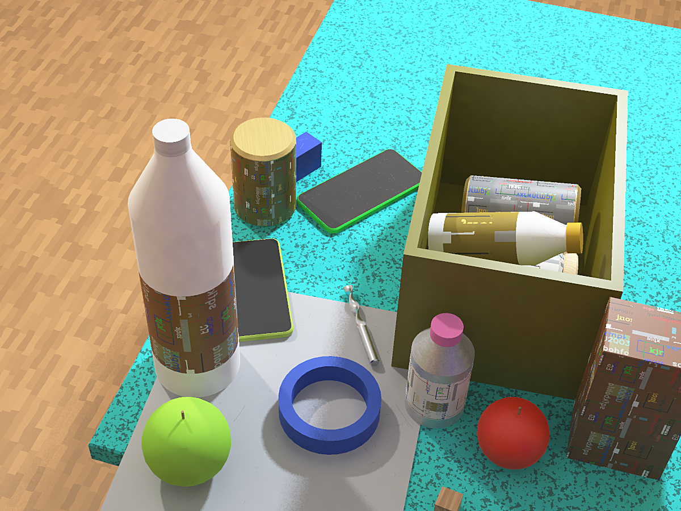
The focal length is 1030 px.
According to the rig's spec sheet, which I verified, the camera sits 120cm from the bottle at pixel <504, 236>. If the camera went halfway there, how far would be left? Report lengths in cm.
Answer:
That comes to 60cm.
